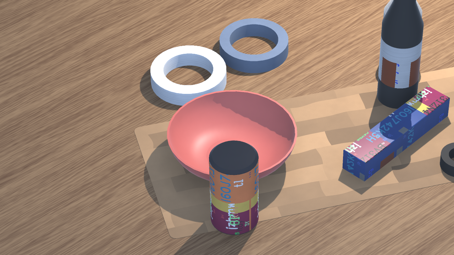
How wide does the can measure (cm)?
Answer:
6
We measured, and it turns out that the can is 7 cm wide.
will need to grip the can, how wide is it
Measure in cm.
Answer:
7
